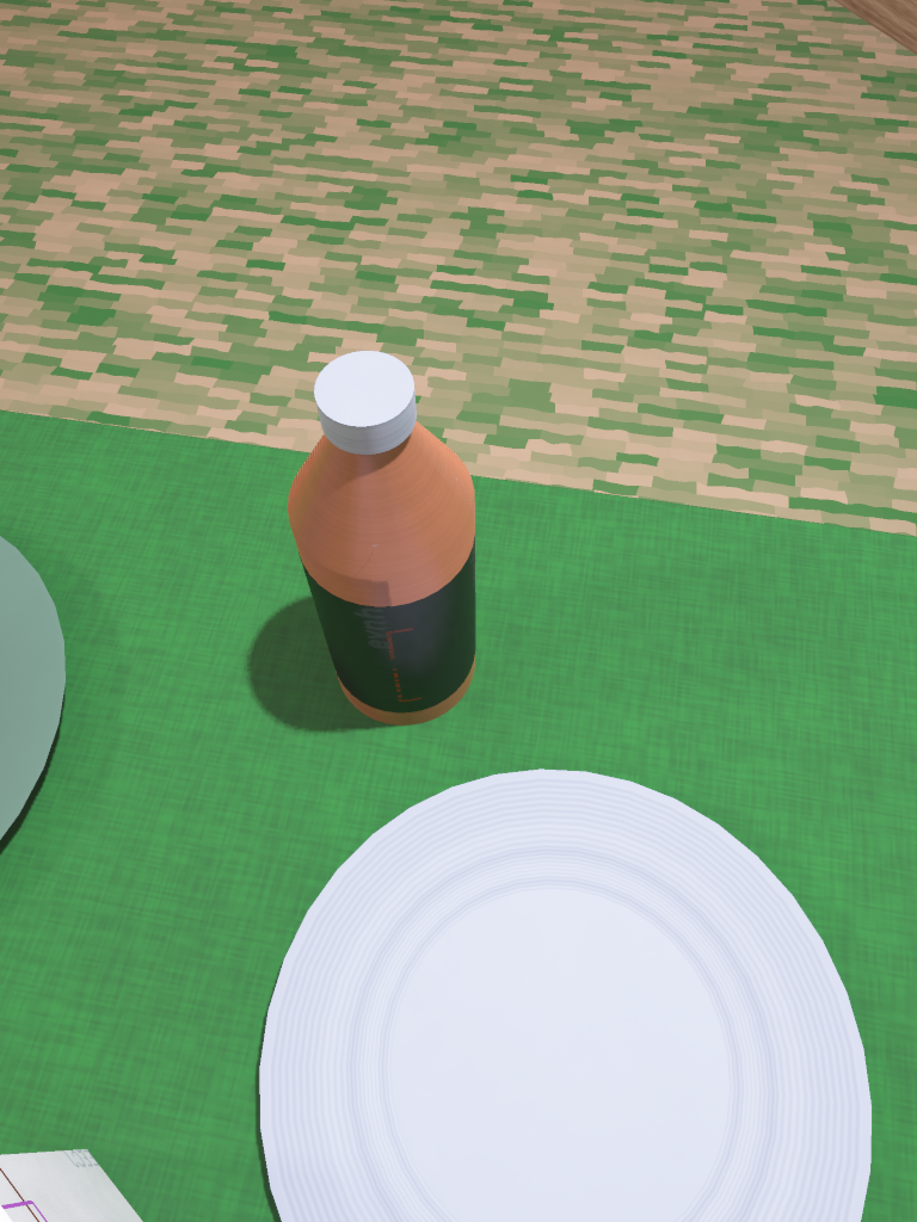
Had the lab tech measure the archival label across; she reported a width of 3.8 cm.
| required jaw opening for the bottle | 6 cm |
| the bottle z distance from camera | 30 cm |
